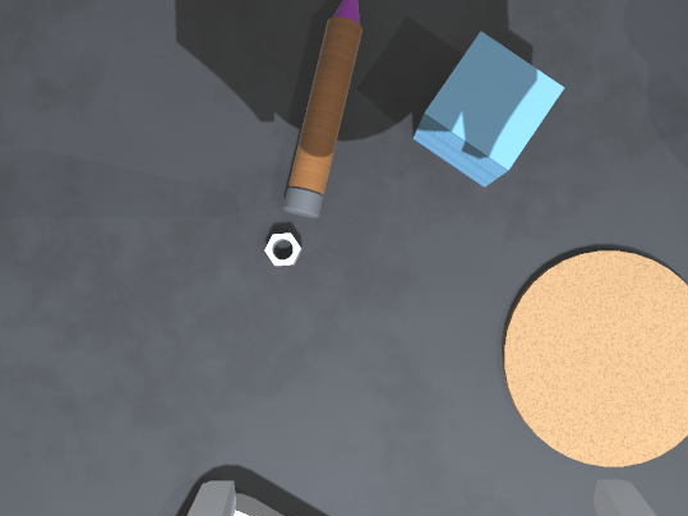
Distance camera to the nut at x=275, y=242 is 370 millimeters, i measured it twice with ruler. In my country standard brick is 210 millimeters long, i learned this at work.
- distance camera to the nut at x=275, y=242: 370 millimeters
